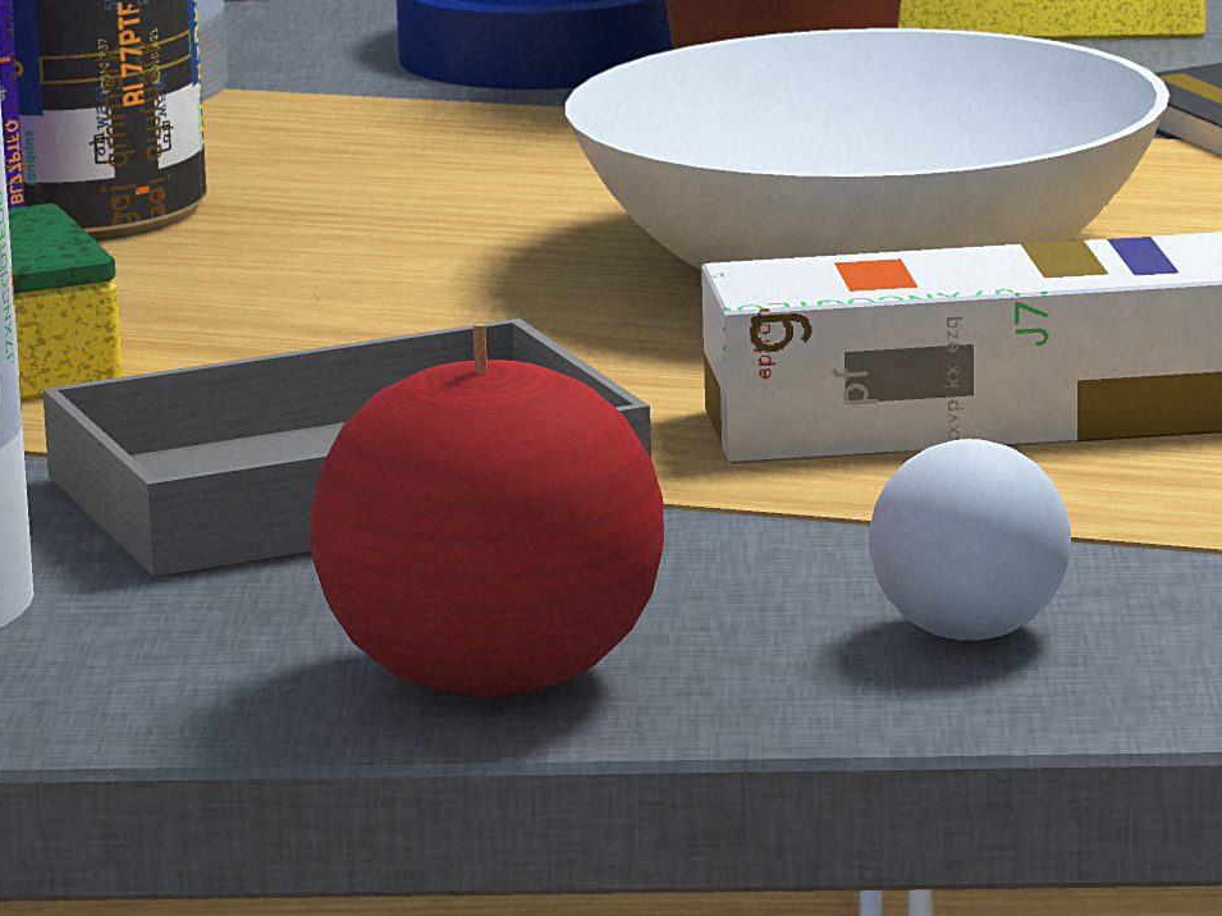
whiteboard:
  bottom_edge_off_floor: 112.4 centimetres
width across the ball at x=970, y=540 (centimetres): 4.1
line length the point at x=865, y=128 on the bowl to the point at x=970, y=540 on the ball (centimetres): 36
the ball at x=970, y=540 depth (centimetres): 106.5
